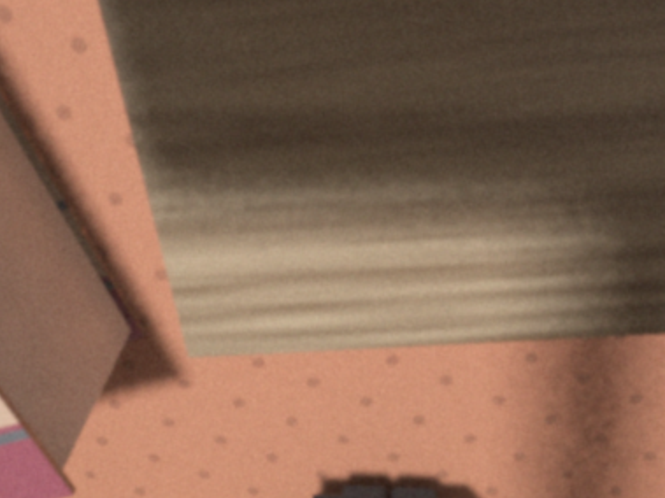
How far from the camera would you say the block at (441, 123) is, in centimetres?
5.4 centimeters

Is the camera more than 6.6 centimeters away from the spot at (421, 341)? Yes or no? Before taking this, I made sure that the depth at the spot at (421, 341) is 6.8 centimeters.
yes

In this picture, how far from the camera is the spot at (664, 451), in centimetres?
12.6 centimeters

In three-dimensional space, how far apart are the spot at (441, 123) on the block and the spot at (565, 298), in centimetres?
2.2 centimeters

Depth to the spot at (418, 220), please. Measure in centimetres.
6.1 centimeters

